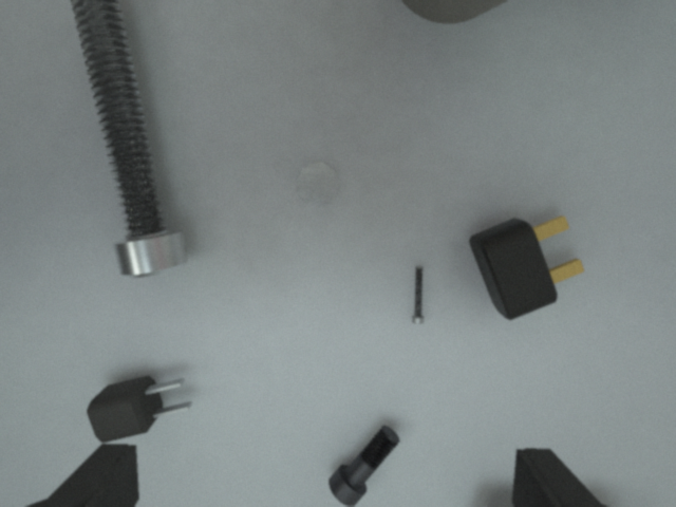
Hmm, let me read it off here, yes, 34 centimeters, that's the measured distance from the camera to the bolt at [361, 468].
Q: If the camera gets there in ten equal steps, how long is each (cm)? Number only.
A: 3.4
